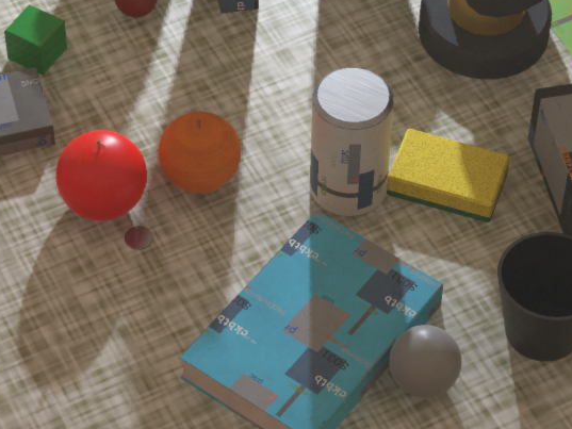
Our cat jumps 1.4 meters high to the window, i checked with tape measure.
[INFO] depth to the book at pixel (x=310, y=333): 1.7 meters
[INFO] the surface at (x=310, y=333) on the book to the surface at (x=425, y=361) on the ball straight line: 0.1 meters
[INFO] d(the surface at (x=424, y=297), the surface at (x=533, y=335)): 0.1 meters
